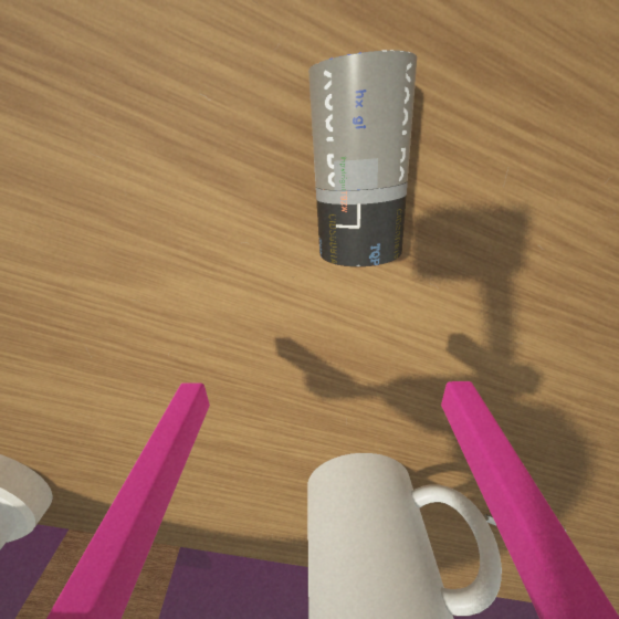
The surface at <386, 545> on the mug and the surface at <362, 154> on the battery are 19.2 cm apart.
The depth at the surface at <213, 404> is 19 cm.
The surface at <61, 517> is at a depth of 25.2 cm.
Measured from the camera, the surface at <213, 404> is 19 cm away.
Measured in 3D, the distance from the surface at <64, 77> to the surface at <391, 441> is 25 cm.
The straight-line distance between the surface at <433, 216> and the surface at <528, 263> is 5.6 cm.
